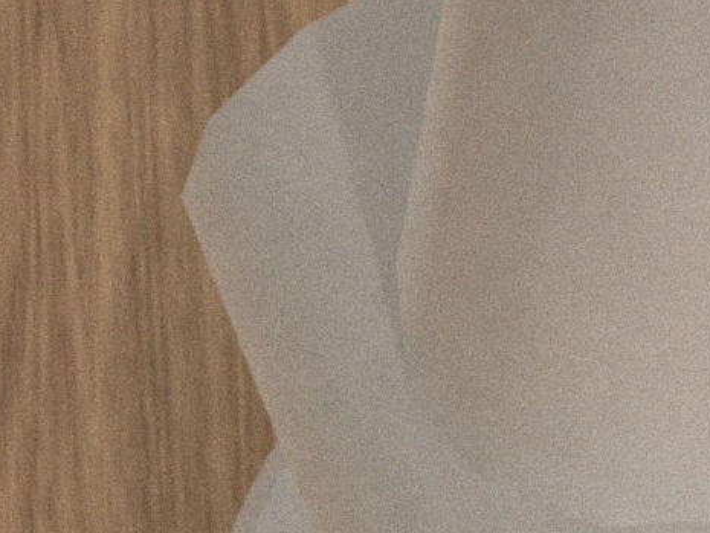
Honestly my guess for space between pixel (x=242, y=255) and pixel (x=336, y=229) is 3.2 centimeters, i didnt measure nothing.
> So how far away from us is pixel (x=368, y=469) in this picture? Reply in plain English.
71.9 centimeters, roughly.
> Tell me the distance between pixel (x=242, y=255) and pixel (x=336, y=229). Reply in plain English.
~2.4 centimeters
